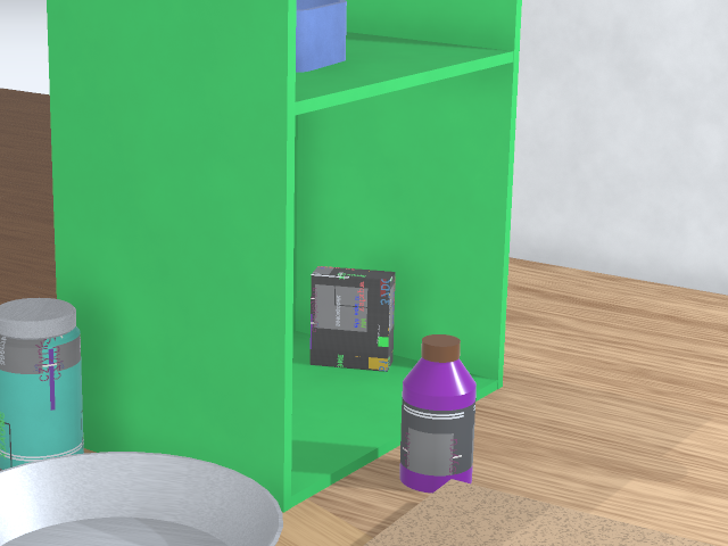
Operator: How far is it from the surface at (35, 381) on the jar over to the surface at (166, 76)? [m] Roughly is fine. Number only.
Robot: 0.25
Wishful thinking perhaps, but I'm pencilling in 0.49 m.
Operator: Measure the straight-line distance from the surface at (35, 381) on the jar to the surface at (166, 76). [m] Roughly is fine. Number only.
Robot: 0.25
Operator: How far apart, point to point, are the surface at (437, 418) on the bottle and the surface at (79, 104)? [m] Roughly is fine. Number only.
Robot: 0.37
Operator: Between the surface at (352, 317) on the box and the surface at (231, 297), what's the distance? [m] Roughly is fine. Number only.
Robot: 0.3
